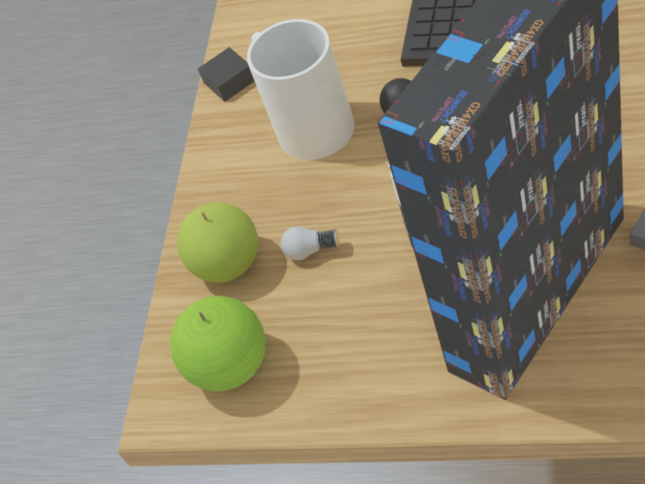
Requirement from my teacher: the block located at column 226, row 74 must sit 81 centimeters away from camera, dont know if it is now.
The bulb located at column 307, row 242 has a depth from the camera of 94.5 centimeters.
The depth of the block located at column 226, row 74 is 109.8 centimeters.
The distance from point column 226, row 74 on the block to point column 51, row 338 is 99.9 centimeters.
